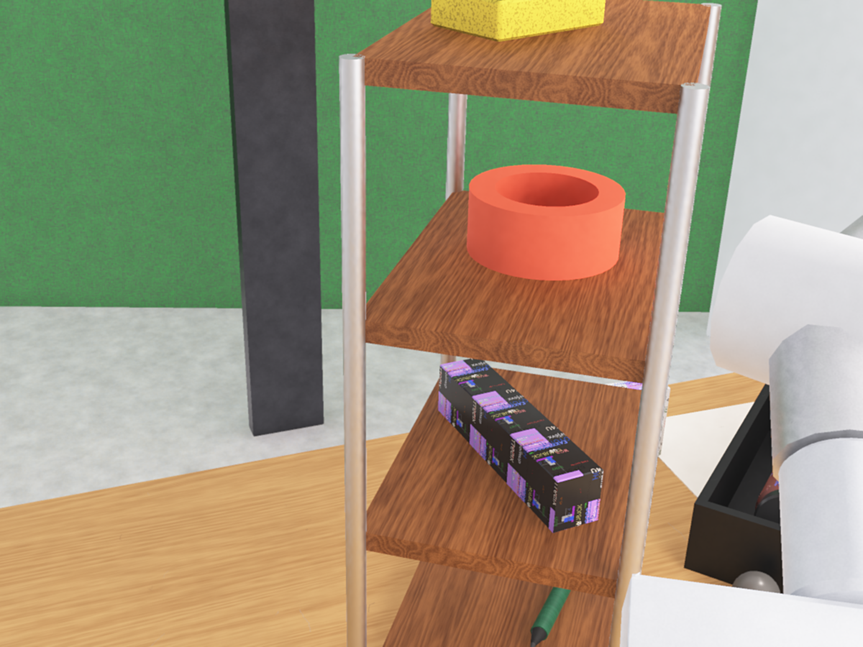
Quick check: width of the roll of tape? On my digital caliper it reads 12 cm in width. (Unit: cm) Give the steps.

Actual span = 12.0 cm, as given
There's nothing to calculate: the width is 12.0 cm.
